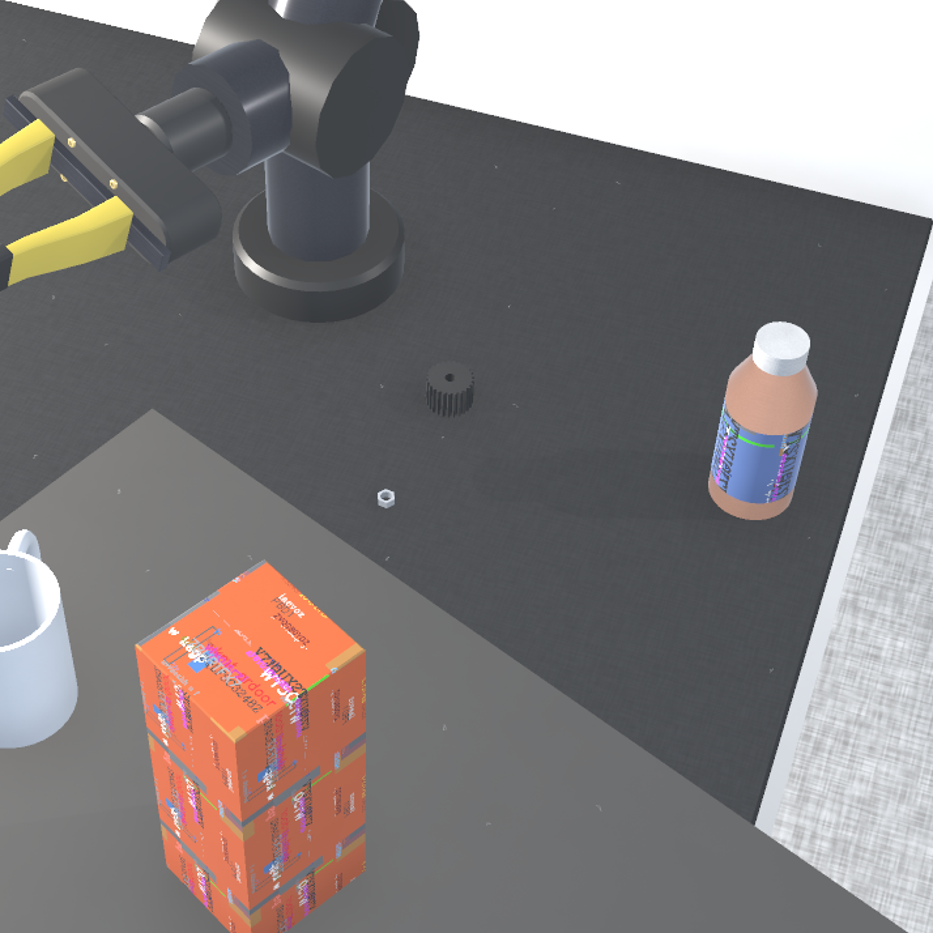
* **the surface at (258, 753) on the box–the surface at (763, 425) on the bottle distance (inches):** 15.8
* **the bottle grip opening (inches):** 1.9
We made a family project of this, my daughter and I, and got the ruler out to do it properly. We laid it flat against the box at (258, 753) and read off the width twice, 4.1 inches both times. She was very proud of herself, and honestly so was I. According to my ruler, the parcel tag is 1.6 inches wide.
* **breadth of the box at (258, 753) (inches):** 4.1
